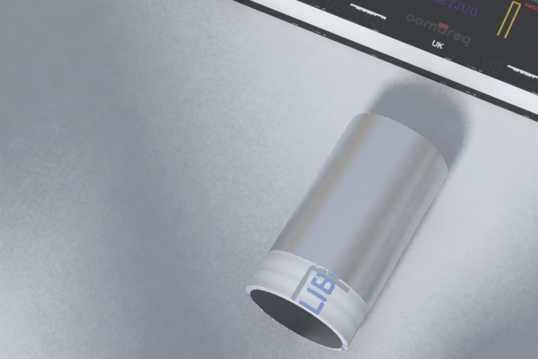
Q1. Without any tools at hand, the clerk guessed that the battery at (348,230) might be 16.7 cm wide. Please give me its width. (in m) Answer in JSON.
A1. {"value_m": 0.032}

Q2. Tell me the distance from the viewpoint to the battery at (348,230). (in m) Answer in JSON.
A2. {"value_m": 0.283}

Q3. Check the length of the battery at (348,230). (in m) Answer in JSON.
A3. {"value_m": 0.067}

